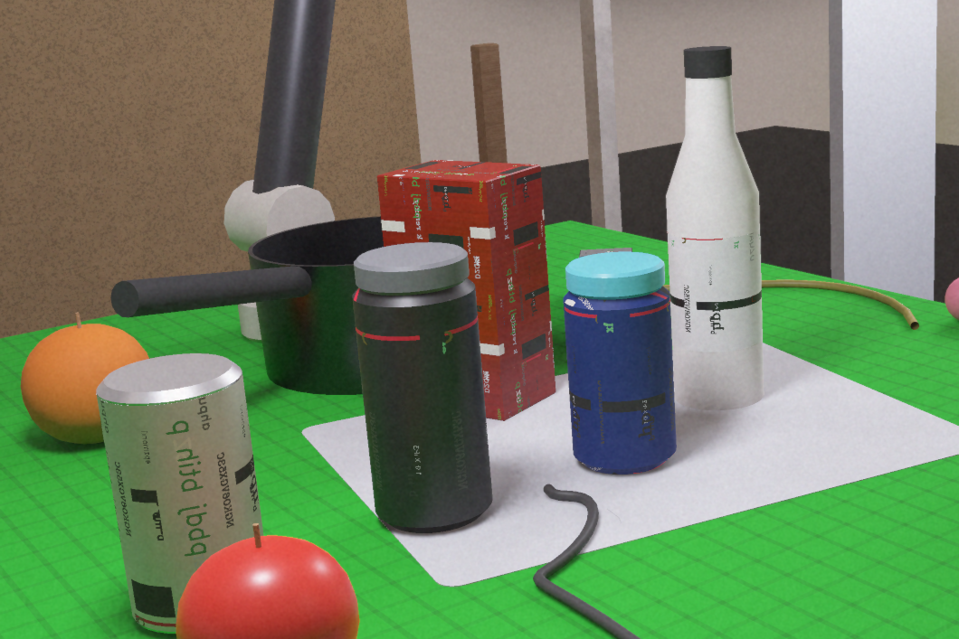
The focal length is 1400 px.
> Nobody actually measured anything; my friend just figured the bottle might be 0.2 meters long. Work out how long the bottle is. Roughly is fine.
0.23 meters
